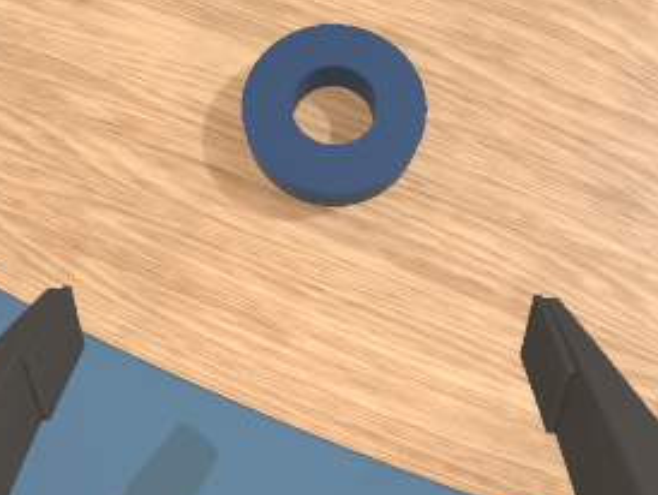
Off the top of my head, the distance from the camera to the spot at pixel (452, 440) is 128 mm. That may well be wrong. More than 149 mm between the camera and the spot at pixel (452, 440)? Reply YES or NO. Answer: YES.
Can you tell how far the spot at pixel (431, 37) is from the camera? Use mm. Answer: 260 mm.
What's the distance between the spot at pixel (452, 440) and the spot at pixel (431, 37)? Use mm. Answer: 165 mm.
